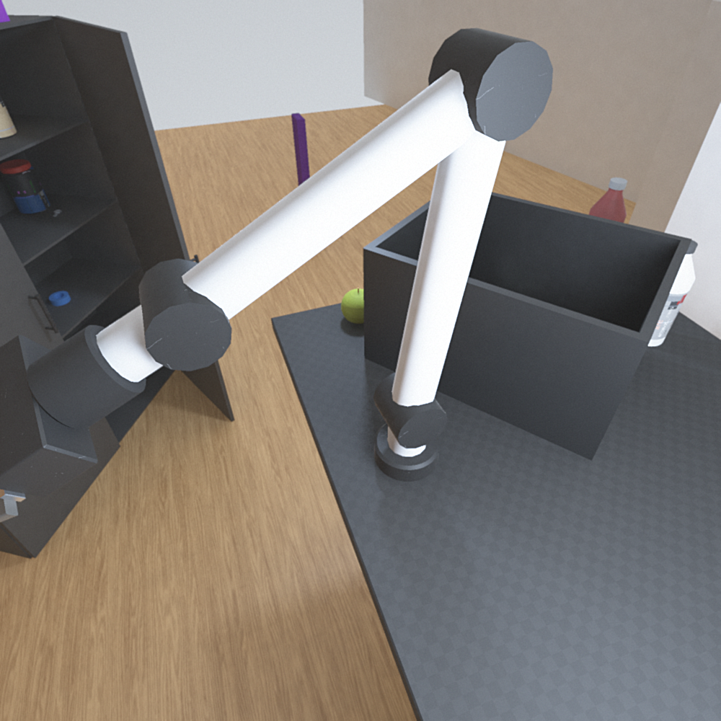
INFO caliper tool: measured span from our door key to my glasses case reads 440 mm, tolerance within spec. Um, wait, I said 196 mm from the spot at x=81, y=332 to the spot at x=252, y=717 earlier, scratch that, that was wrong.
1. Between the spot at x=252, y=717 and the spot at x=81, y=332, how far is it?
~1096 mm
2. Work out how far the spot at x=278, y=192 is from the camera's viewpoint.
~3377 mm
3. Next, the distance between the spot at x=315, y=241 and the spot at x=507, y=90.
~191 mm
